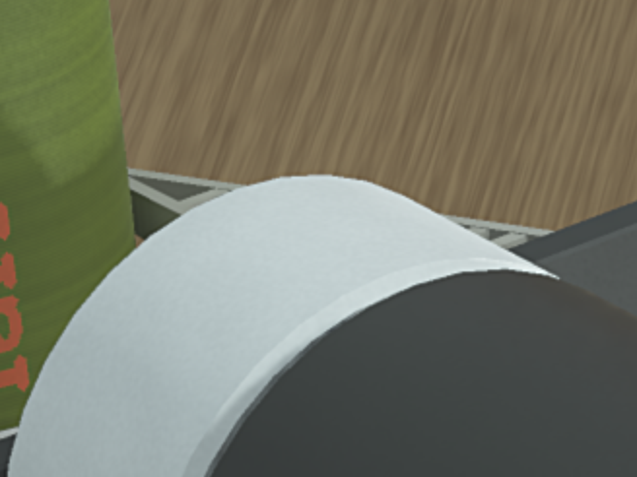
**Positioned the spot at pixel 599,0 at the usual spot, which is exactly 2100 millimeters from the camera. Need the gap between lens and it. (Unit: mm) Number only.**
2100

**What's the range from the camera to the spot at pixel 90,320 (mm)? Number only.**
426

